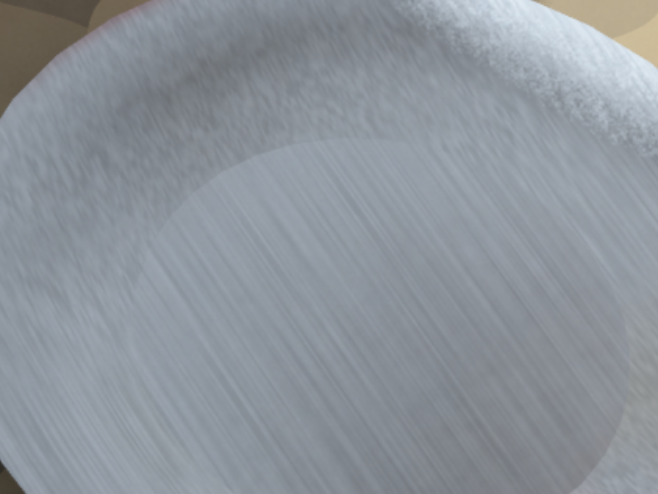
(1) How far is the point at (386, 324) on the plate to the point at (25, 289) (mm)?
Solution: ~91 mm
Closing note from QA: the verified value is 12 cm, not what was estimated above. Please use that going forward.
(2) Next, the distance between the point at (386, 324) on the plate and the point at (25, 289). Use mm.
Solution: Straight line: 120 mm.
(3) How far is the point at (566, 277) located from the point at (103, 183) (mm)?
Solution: I get 157 mm.
